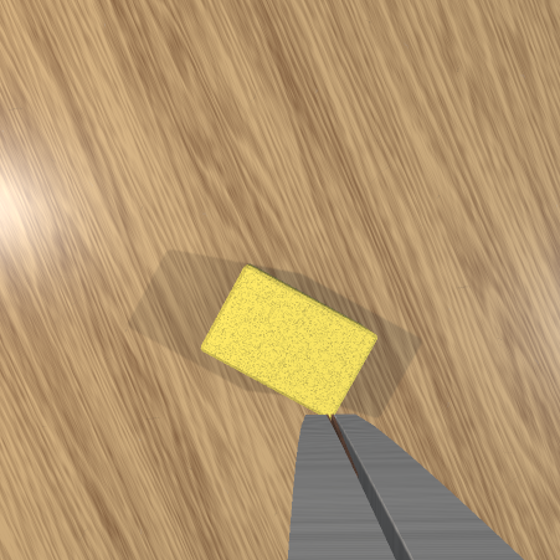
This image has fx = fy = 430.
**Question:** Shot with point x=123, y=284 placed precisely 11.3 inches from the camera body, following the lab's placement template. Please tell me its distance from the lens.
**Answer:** 11.3 inches

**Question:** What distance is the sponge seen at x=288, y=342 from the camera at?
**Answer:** Approximately 10.1 inches

